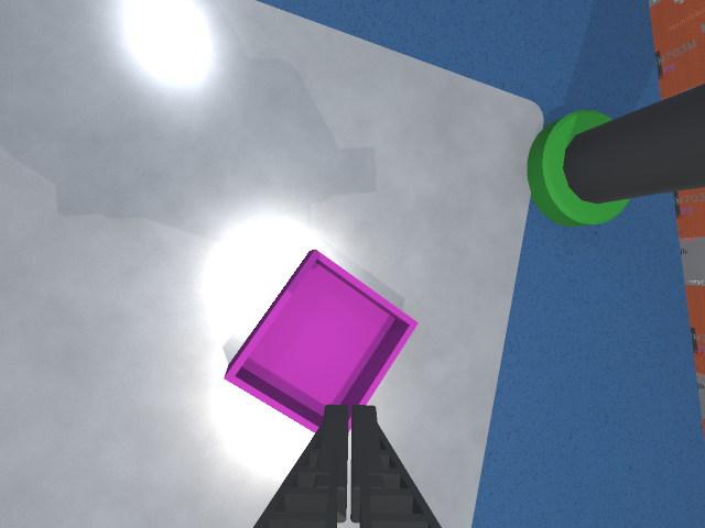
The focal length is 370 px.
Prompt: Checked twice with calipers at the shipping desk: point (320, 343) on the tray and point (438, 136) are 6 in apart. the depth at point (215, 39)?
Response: 8.3 in

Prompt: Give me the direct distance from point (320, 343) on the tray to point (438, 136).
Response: 6 in

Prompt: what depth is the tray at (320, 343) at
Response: 8.7 in

